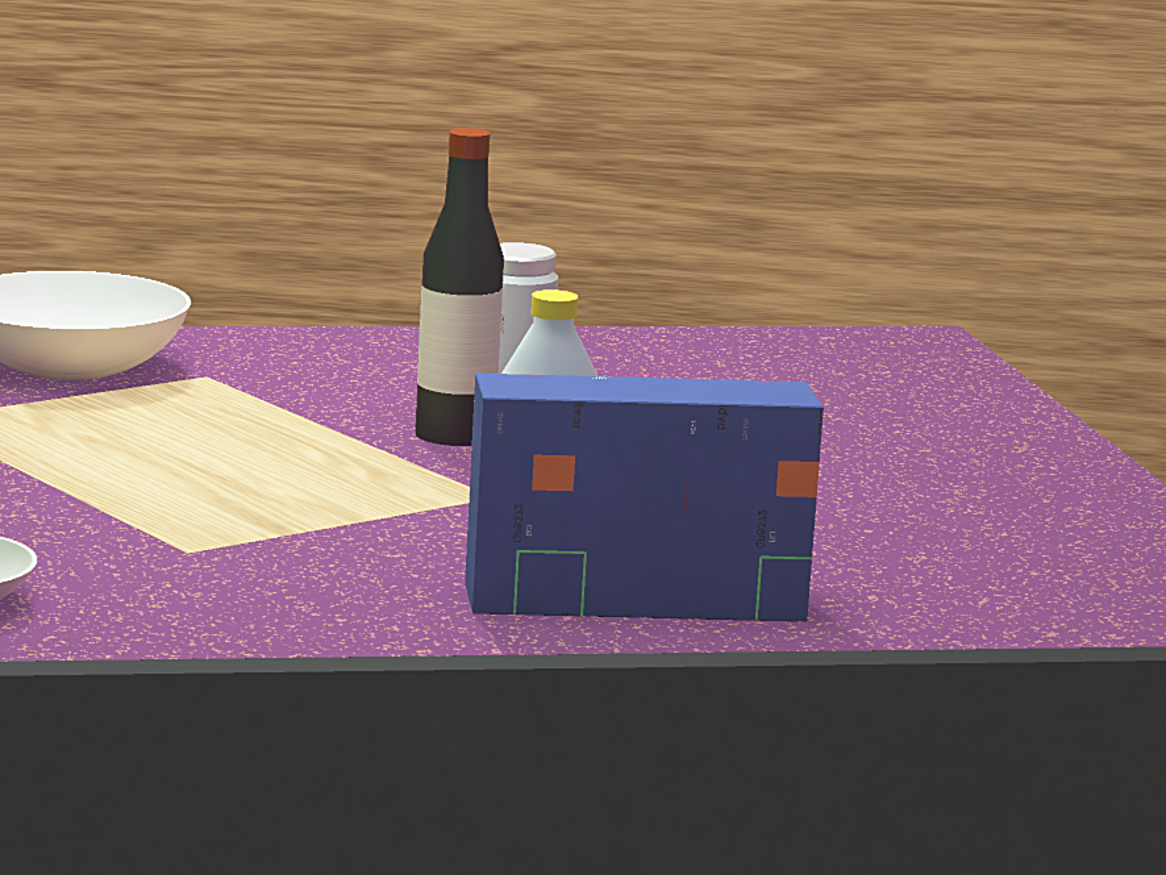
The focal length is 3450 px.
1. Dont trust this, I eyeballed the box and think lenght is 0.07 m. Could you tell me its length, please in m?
0.22
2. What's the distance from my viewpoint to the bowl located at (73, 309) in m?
2.82
